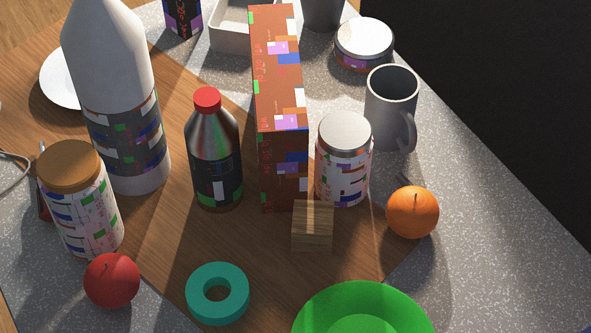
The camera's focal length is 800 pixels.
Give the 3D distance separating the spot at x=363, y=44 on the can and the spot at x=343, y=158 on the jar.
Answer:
26 centimeters
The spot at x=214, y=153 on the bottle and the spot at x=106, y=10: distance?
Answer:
19 centimeters
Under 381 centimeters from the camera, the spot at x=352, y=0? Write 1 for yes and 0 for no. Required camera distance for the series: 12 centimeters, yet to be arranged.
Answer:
1
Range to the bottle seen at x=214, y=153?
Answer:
89 centimeters
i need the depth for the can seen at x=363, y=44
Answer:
111 centimeters
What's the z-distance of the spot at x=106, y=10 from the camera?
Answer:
80 centimeters
